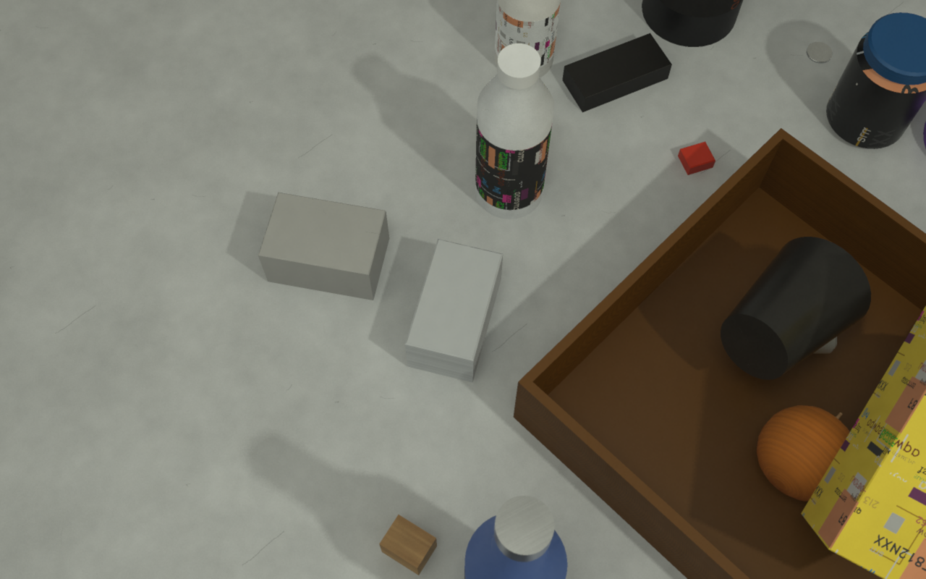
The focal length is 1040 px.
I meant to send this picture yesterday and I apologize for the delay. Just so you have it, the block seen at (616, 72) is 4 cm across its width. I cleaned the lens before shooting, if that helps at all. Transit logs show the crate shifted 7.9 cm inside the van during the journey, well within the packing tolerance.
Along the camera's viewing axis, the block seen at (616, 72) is 83 cm out.
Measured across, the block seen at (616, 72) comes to 4 cm.
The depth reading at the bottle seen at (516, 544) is 47 cm.
